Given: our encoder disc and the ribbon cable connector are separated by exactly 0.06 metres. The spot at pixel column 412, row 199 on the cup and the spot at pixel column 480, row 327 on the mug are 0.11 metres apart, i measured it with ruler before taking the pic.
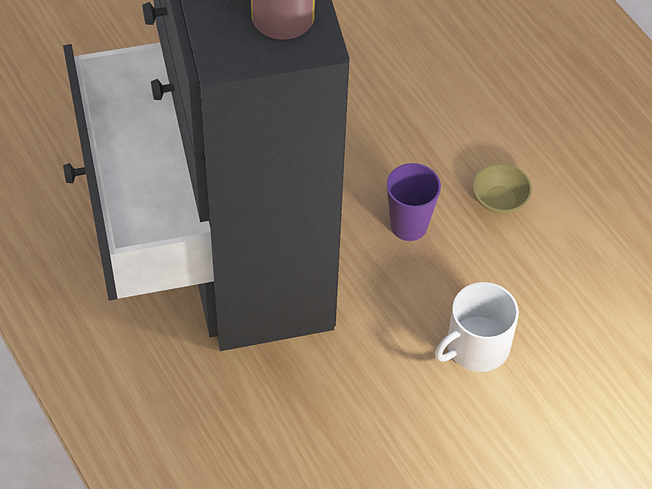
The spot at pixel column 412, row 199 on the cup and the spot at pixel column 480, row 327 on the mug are 0.11 metres apart.
